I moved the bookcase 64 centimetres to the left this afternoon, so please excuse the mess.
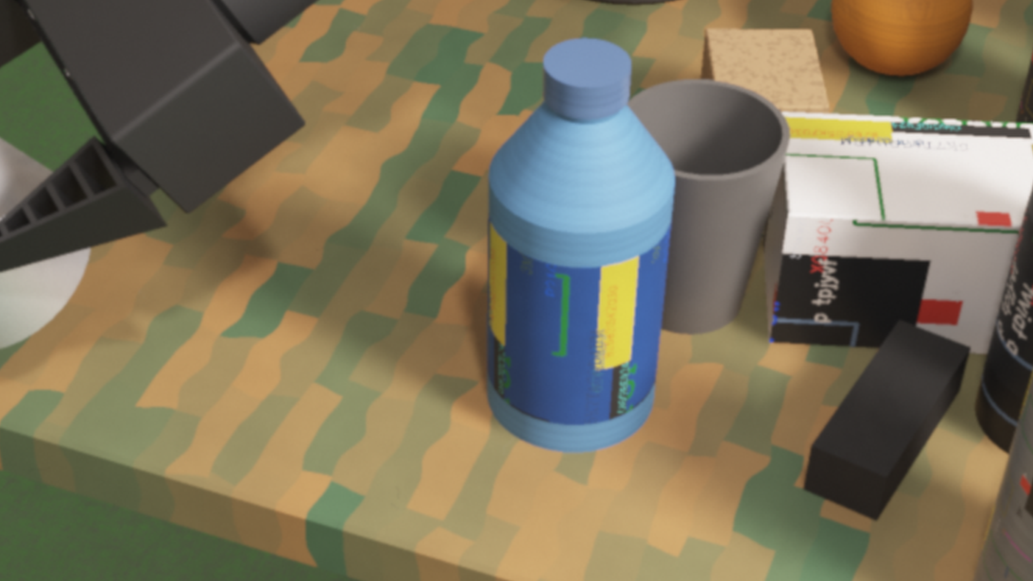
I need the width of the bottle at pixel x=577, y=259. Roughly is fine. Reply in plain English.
Around 6 centimetres, I'd say.
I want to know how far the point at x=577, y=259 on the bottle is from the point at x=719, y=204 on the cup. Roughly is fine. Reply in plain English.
Estimated: 9 centimetres.
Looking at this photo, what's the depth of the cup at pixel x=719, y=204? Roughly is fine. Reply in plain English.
70 centimetres.
